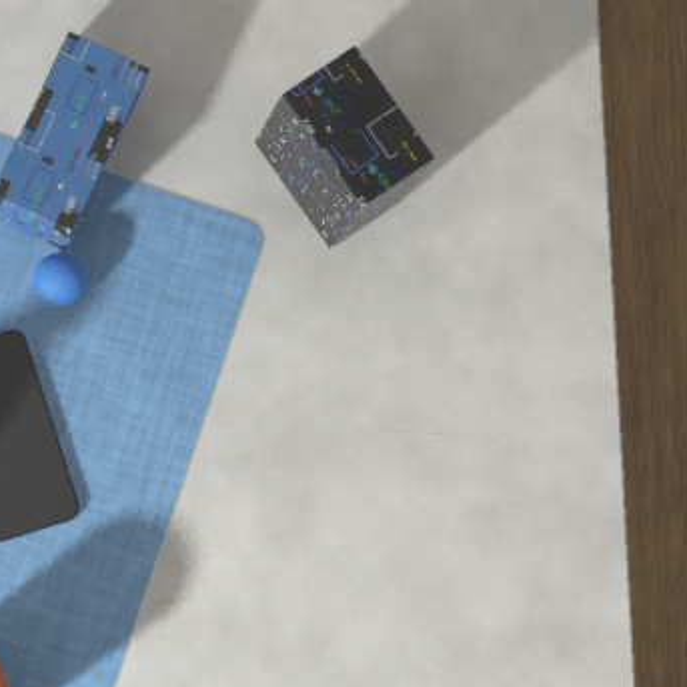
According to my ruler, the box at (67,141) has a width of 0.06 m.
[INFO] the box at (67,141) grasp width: 0.06 m.
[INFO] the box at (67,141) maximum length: 0.14 m.
